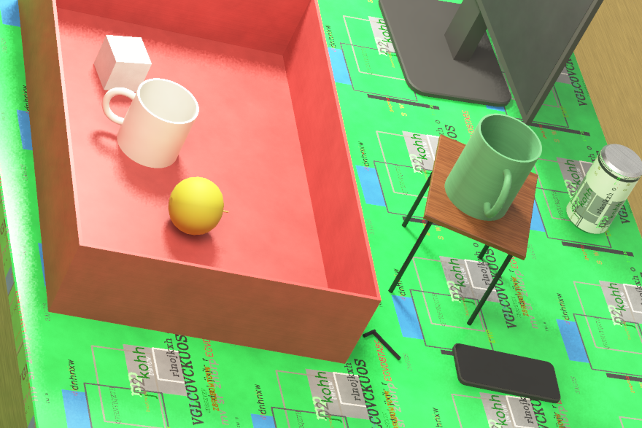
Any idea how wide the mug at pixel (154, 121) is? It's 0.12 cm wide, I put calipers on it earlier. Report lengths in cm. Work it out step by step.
0.12 cm can't be right, so I'll go by the picture.
Distance ≈ 376.5 cm
Opposite edges: (103, 97), (186, 137)
Span in the image = √((186 − 103)² + (137 − 97)²) = 92 px
Focal length ≈ 2850 px
Real span = distance × span in the image ÷ focal length = 376.5 × 92 ÷ 2850 = 12.2 cm
